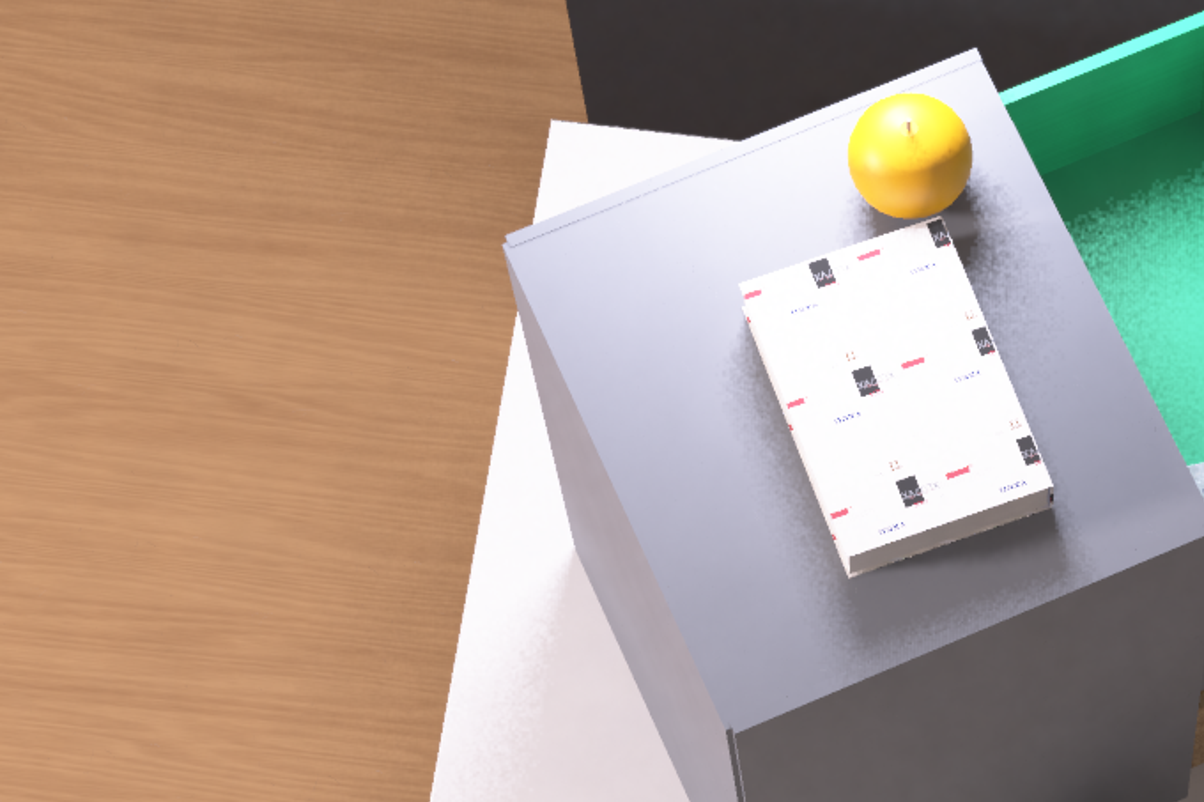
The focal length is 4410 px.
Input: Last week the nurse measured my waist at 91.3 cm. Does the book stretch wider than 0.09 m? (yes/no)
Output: yes
